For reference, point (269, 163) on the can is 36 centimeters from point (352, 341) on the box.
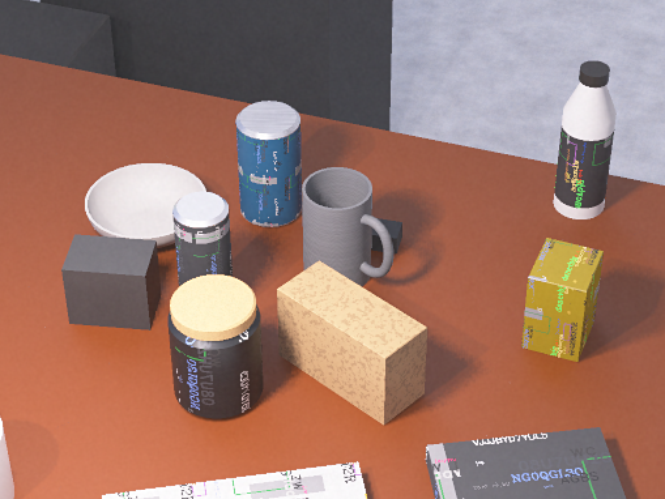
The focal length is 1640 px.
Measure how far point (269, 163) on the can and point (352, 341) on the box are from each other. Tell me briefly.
According to the information above, 36 centimeters.
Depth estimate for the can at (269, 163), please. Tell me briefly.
That's 223 centimeters.
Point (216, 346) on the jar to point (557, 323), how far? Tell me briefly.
I get 44 centimeters.
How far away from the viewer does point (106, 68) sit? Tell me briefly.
347 centimeters.
